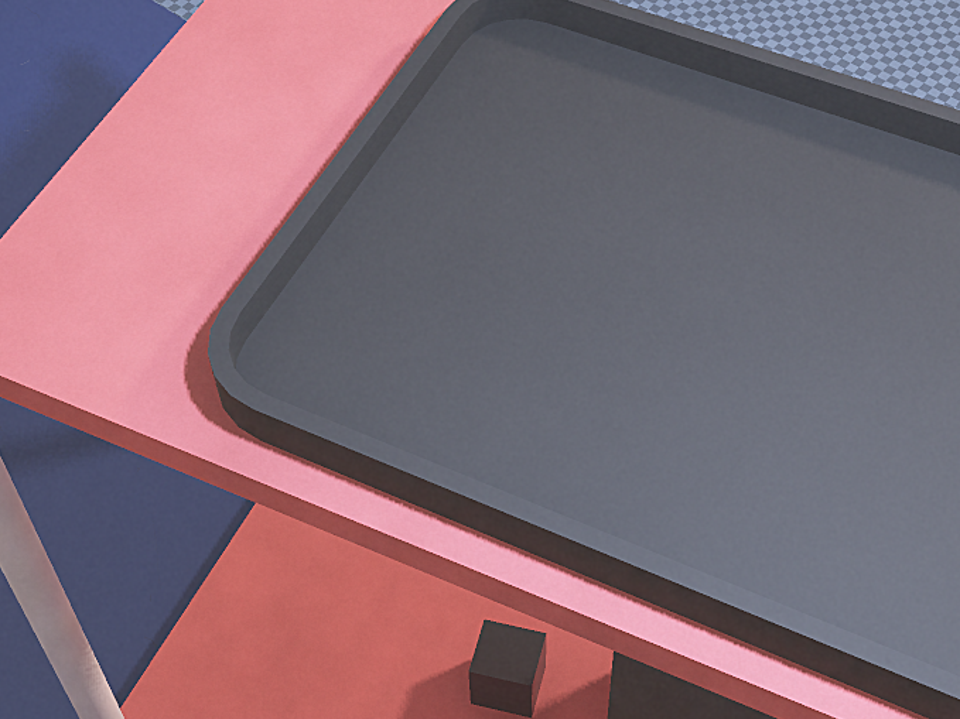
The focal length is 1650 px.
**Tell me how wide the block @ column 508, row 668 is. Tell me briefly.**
Roughly 3.2 centimeters.

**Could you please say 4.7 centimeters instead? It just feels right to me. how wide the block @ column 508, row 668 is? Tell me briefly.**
3.2 centimeters wide.

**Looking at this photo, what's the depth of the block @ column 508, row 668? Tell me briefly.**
Around 73.7 centimeters.

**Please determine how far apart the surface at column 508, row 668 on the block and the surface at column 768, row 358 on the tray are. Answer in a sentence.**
That's roughly 27.6 centimeters.

